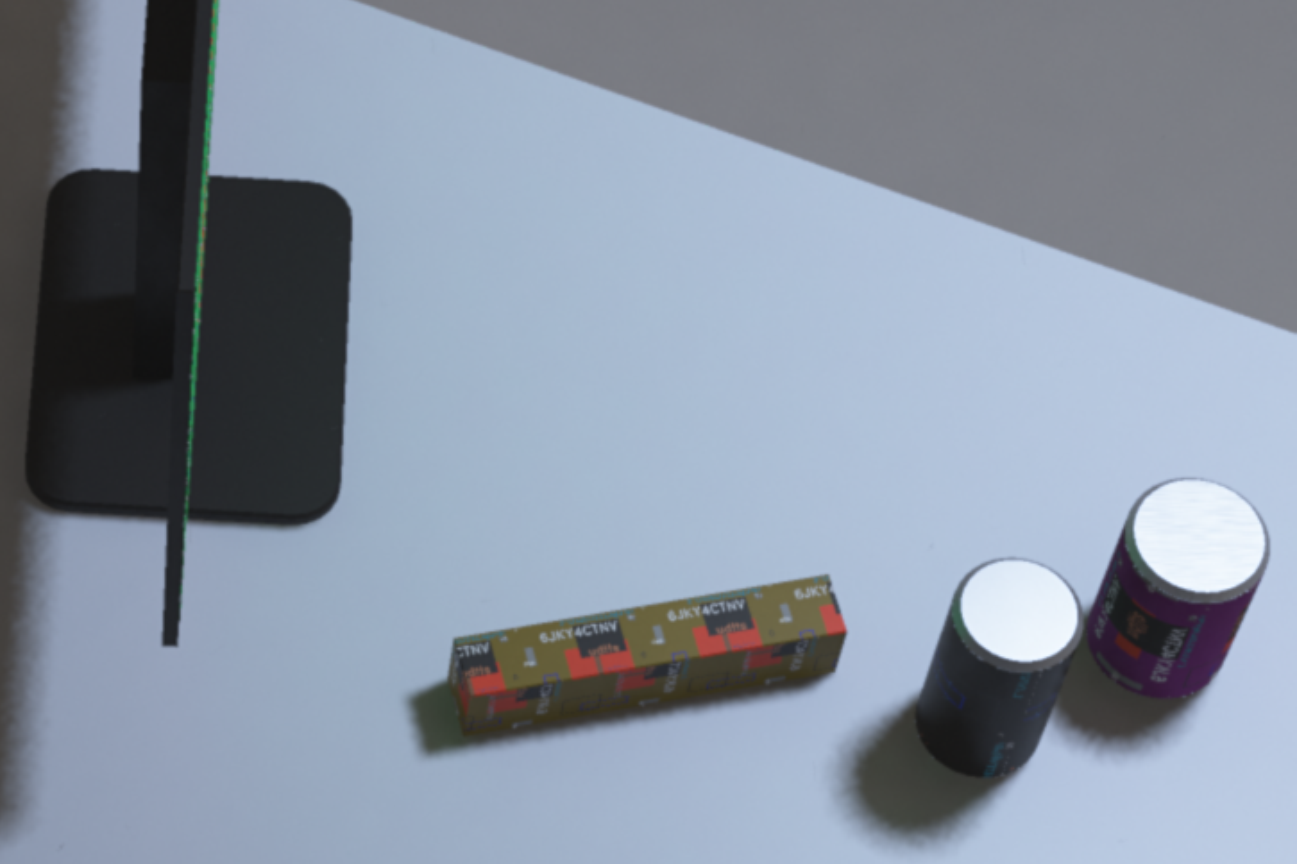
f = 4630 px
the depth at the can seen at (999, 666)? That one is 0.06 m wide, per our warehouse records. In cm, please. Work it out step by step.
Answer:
Actual size = 6.0 cm (as stated)
Opposite edges: (936, 646), (1059, 688)
Apparent size = √((1059 − 936)² + (688 − 646)²) = 130 px
Depth = focal length × actual size ÷ apparent size = 4630 × 6.0 ÷ 130 = 213.7 cm
